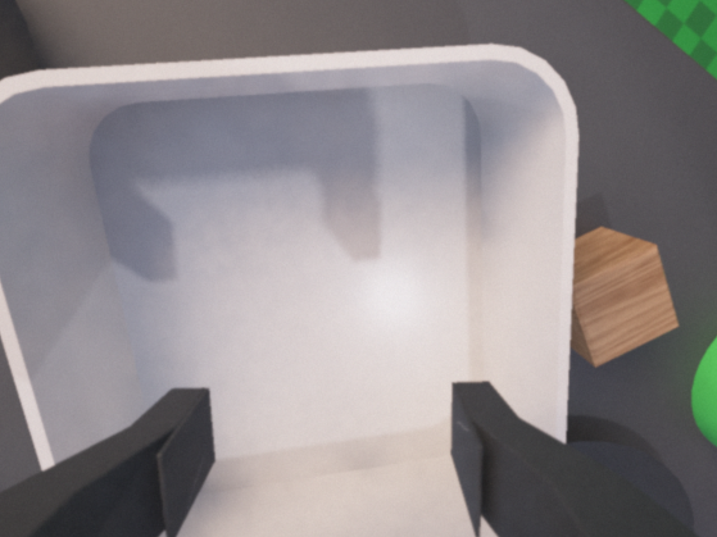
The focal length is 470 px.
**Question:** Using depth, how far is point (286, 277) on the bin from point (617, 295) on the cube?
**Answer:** 12.9 centimeters

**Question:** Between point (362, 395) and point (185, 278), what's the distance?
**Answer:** 9.2 centimeters

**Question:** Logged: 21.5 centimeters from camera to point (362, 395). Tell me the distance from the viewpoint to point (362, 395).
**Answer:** 21.5 centimeters

